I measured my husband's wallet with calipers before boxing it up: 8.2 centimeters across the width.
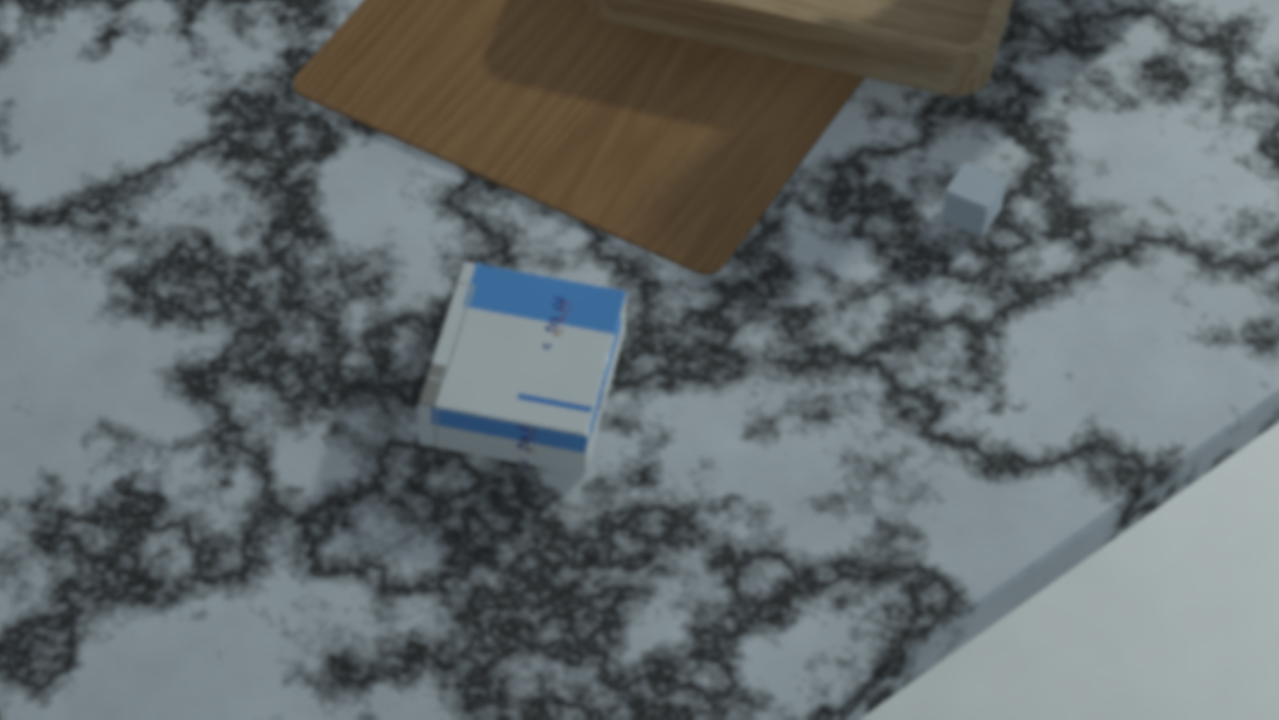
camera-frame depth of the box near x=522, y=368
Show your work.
True size ≈ 8.0 cm
Opposite edges: (436, 351), (608, 383)
Apparent size = √((608 − 436)² + (383 − 351)²) = 175 px
Focal length ≈ 3710 px
Depth = focal length × true size / apparent size = 3710 × 8.0 / 175 = 169.6 cm
